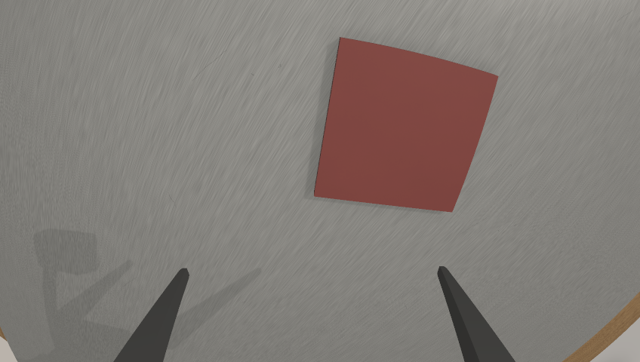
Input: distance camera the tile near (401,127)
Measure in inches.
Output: 6.3 inches.
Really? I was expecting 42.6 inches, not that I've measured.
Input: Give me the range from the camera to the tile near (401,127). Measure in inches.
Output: 6.3 inches.
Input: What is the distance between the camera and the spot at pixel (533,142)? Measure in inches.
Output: 6.7 inches.
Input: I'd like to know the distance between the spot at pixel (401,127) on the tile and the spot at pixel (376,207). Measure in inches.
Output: 2.1 inches.
